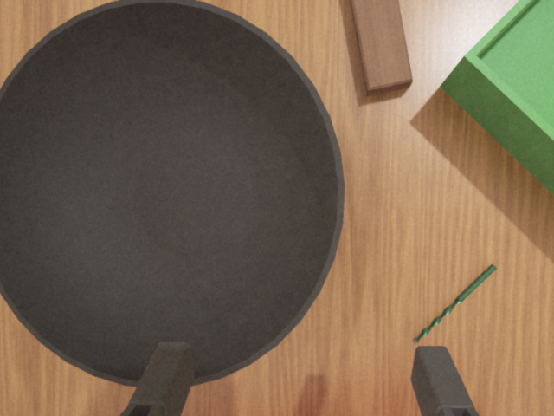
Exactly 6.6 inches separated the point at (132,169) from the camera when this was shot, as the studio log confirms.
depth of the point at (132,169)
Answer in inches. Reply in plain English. Depth: 6.6 inches.
